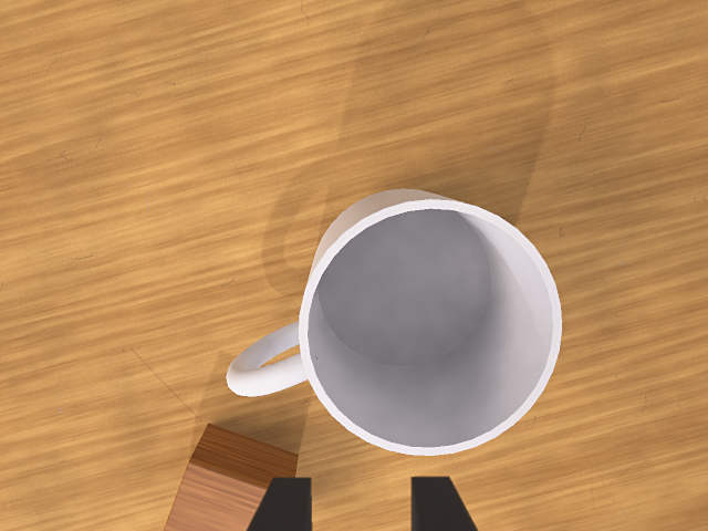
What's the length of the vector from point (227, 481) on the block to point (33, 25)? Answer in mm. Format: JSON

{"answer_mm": 217}

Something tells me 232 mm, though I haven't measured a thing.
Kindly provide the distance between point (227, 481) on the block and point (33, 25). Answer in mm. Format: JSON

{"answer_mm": 217}

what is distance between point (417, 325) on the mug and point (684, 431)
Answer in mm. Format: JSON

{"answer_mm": 148}

